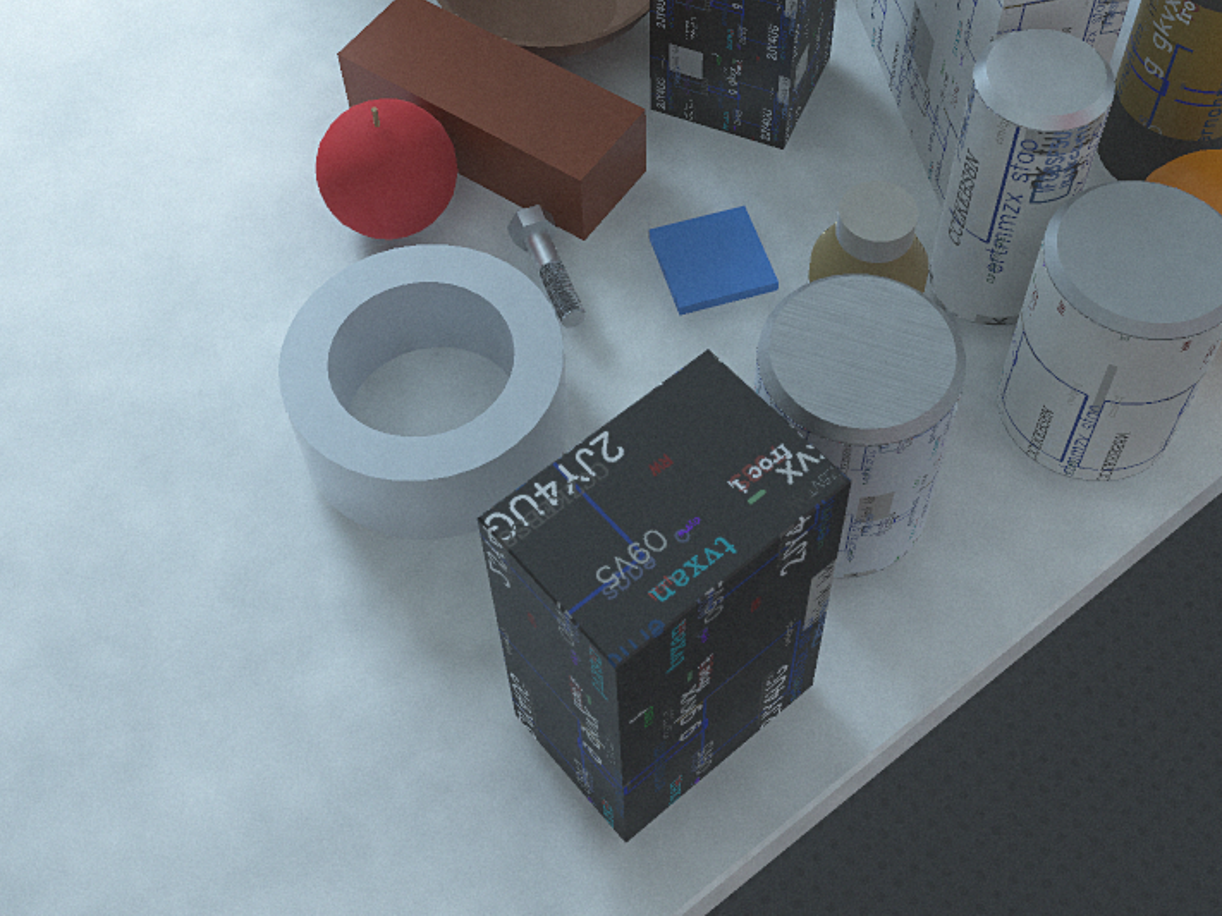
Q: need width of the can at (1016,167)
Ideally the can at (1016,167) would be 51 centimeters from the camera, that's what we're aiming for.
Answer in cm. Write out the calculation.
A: Distance ≈ 64.9 cm
Opposite edges: (953, 156), (1073, 195)
Size in the image = √((1073 − 953)² + (195 − 156)²) = 126 px
Focal length ≈ 1640 px
Real size = distance × size in the image / focal length = 64.9 × 126 / 1640 = 5.0 cm
